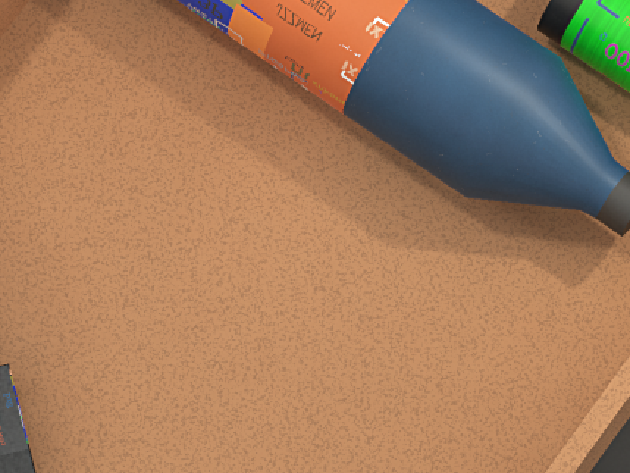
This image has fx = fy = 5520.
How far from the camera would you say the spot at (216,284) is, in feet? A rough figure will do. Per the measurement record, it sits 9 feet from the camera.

9 feet

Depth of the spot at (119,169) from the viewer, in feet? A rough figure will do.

9 feet

